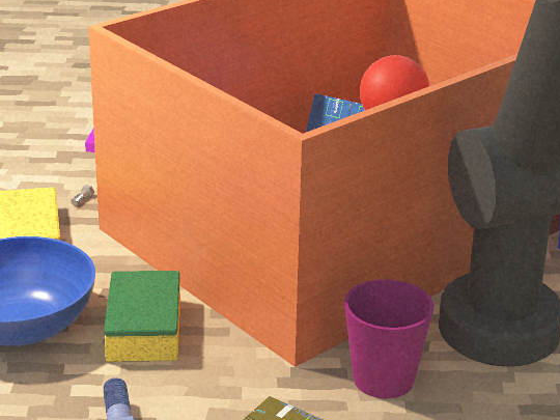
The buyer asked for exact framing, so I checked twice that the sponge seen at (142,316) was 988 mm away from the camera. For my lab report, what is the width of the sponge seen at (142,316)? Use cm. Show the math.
Depth = 98.8 cm (from the question)
Edge pixels: (106, 316), (178, 316)
Span in the image = 178 - 106 = 72 px
Focal length ≈ 1310 px
Real span = depth × span in the image / focal length = 98.8 × 72 / 1310 = 5.4 cm
